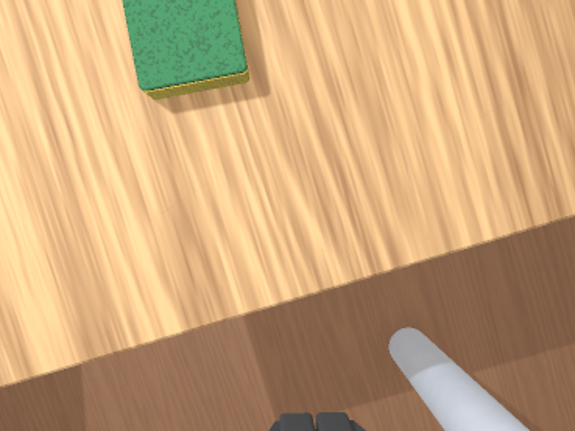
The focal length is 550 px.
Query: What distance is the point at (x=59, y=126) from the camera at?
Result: About 40.3 cm.
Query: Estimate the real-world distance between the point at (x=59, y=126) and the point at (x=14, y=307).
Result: About 13.9 cm.
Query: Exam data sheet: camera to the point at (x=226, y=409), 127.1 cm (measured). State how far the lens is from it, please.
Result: 127.1 cm.
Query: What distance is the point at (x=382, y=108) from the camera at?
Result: About 40.4 cm.
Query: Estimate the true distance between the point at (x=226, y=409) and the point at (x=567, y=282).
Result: About 84 cm.
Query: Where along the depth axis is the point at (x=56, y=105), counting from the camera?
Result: About 40.3 cm.
